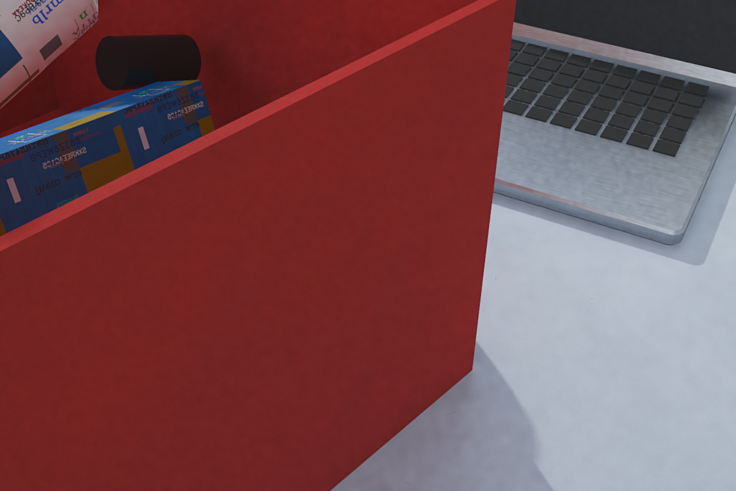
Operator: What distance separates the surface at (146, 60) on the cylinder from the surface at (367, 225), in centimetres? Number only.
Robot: 18.2
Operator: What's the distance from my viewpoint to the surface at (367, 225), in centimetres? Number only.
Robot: 37.8
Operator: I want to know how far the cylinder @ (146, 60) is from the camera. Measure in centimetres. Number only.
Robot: 49
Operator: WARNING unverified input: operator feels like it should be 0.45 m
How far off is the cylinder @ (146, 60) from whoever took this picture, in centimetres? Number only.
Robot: 49
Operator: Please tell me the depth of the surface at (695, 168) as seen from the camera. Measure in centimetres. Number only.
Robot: 65.5
